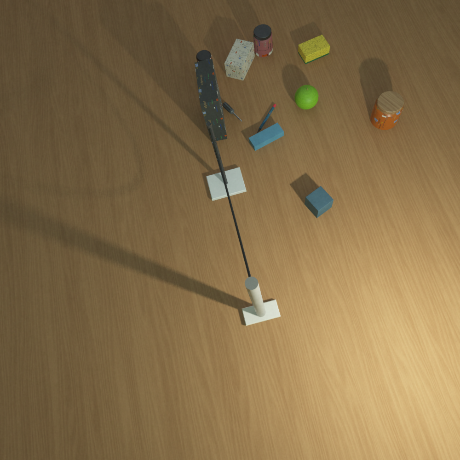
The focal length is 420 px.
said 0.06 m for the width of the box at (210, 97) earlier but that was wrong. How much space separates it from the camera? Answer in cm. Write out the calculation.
Real size ≈ 6.3 cm
Endpoints: (200, 102), (220, 98)
Size in the image = √((220 − 200)² + (102 − 98)²) = 20 px
Depth = focal length × real size / size in the image = 420 × 6.3 / 20 = 132.3 cm
